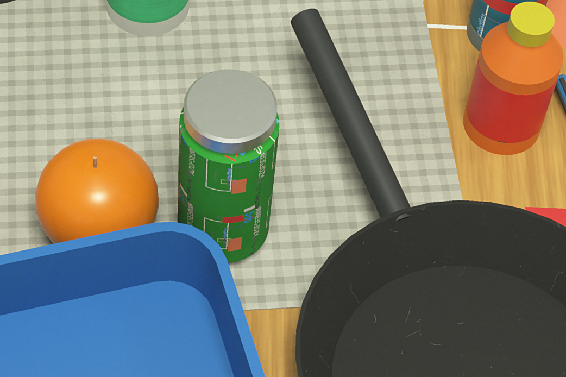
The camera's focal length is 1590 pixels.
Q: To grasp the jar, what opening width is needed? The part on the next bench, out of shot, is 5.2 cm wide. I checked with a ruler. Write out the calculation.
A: Depth ≈ 103.3 cm
Opposite edges: (178, 160), (274, 170)
Apparent size = √((274 - 178)² + (170 - 160)²) = 97 px
Actual size = depth × apparent size / focal length = 103.3 × 97 / 1590 = 6.3 cm
